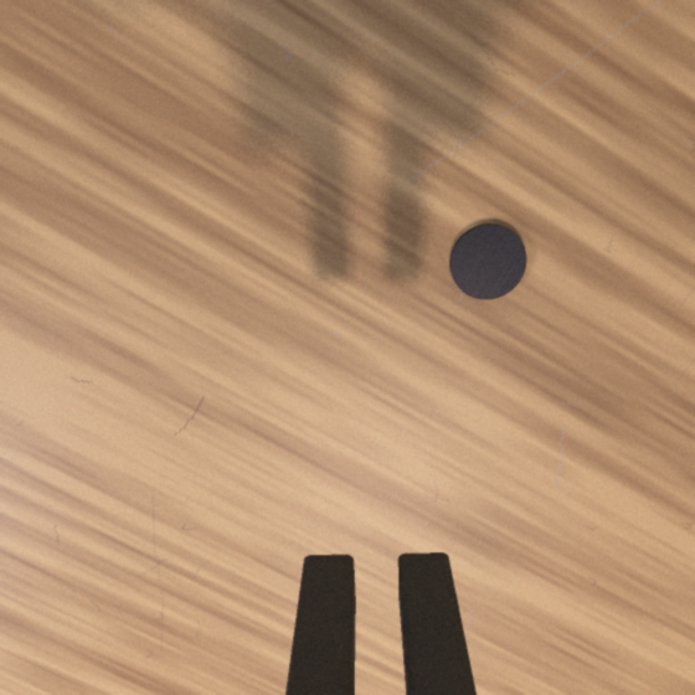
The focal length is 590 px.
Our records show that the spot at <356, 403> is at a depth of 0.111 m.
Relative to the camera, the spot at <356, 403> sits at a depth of 0.111 m.
